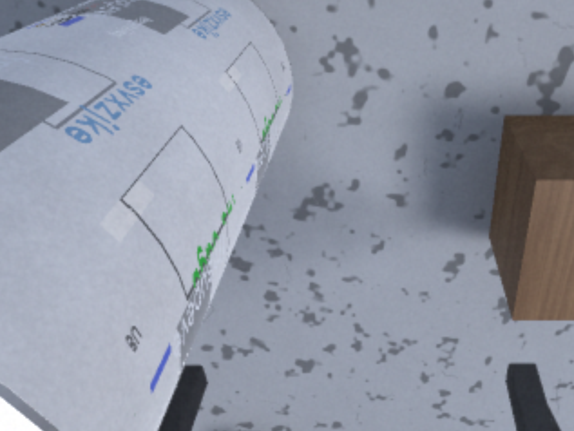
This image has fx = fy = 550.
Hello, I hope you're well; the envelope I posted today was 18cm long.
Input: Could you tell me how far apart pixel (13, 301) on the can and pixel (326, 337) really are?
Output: 17cm
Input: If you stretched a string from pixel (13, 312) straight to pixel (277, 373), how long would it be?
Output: 18.5cm
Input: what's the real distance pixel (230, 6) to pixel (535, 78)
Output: 8.4cm
